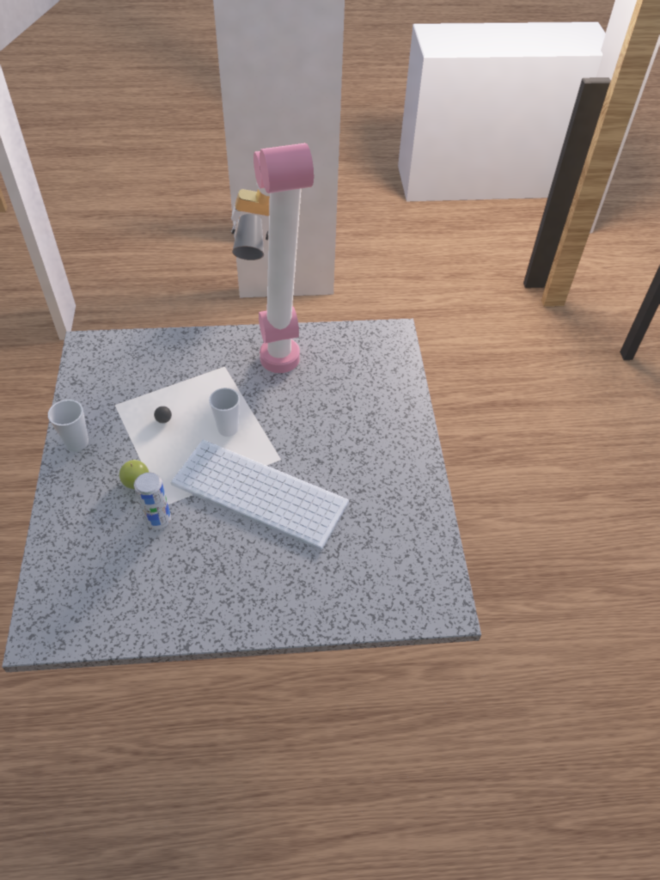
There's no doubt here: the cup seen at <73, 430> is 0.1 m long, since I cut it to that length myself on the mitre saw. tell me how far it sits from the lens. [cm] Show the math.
True size = 10.0 cm, as given
Edge pixels: (58, 401), (86, 446)
Size in pixels = √((86 − 58)² + (446 − 401)²) = 53 px
Focal length ≈ 760 px
Depth = focal length × true size ÷ size in pixels = 760 × 10.0 ÷ 53 = 143.4 cm
